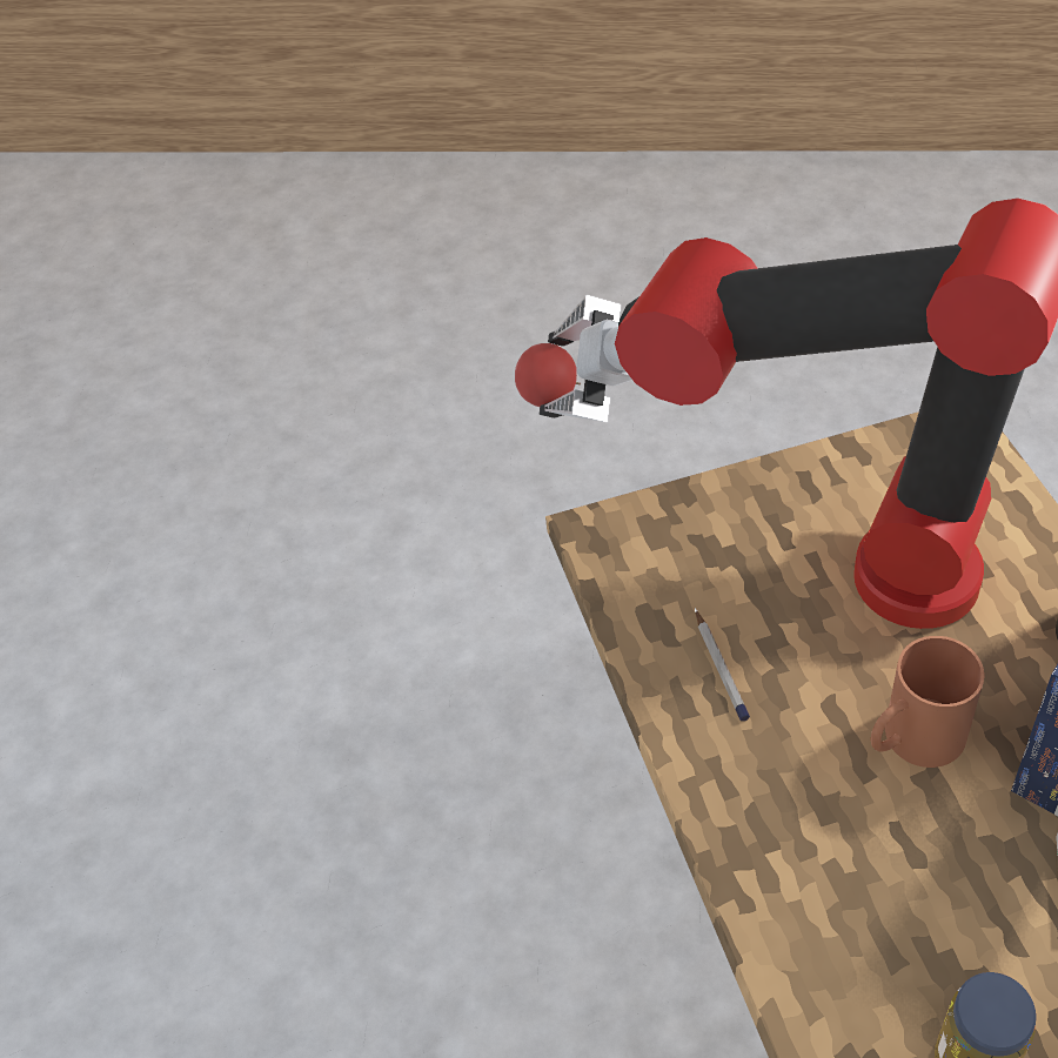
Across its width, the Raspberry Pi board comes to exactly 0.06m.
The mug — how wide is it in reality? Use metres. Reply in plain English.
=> Just about 0.08m.
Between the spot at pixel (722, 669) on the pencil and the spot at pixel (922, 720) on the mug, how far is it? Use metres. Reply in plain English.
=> It comes to 0.22m.
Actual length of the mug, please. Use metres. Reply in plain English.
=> It's 0.13m long.
